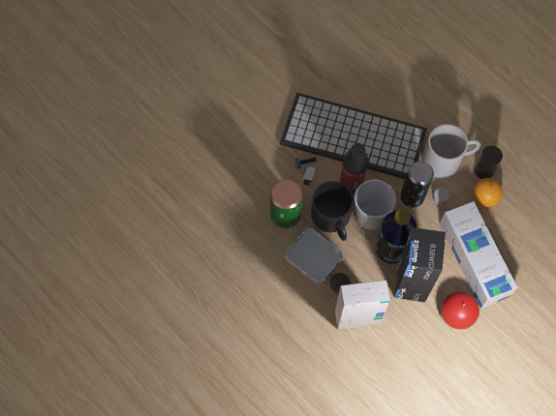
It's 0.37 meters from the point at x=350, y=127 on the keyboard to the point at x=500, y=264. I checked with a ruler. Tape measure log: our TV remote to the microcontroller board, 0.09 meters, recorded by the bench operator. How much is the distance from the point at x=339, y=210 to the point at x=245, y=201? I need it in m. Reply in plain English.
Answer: It comes to 0.17 meters.
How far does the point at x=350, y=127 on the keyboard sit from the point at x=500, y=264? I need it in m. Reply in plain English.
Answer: Straight line: 0.37 meters.
